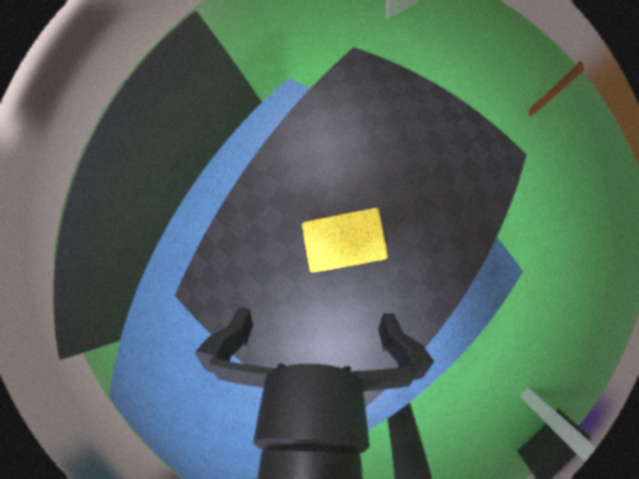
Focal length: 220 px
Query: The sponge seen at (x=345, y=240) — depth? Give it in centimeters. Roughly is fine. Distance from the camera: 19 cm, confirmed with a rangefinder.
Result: 19
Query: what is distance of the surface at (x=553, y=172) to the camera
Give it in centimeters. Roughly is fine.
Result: 66
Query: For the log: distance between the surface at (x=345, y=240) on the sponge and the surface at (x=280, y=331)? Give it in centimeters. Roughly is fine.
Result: 13
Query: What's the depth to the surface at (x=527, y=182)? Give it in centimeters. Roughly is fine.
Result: 71
